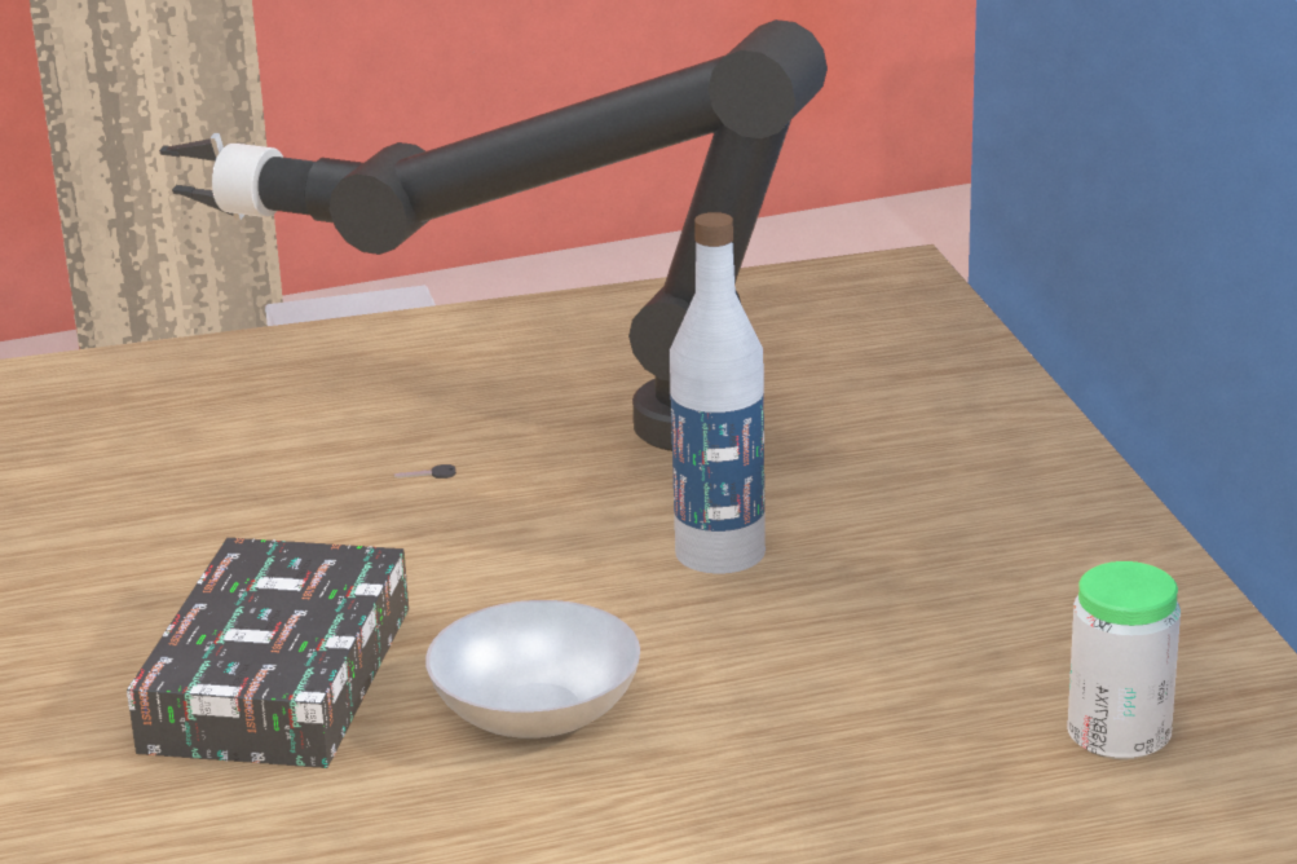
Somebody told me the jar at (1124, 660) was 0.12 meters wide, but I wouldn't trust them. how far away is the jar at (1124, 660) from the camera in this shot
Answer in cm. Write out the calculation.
Real span ≈ 7.6 cm
Edge pixels: (1071, 657), (1175, 663)
Span in the image = √((1175 - 1071)² + (663 - 657)²) = 104 px
Focal length ≈ 2730 px
Distance from the camera = focal length × real span / span in the image = 2730 × 7.6 / 104 = 199.5 cm
